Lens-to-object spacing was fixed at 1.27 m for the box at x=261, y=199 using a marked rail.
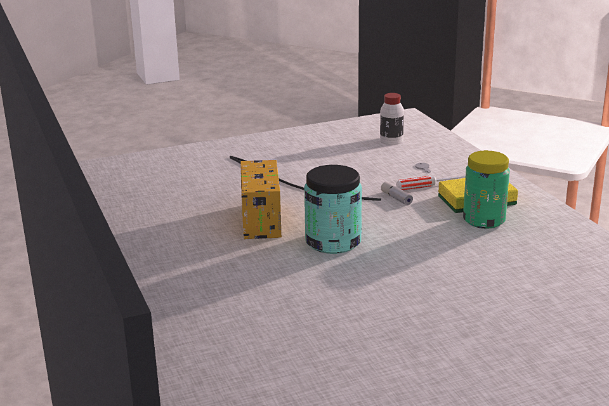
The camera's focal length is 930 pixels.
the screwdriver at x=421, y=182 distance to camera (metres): 1.43
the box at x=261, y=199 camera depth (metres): 1.27
